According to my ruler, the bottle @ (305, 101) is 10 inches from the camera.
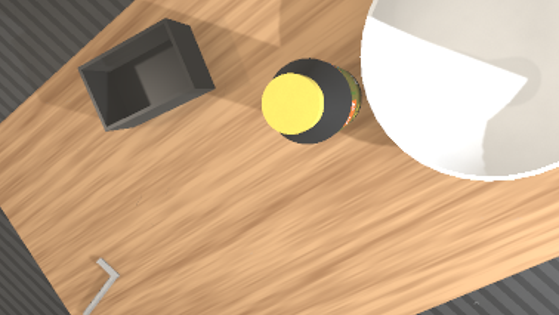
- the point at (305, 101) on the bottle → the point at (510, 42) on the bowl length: 9 inches
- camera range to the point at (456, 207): 16 inches
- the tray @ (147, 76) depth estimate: 18 inches
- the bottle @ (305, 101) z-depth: 10 inches
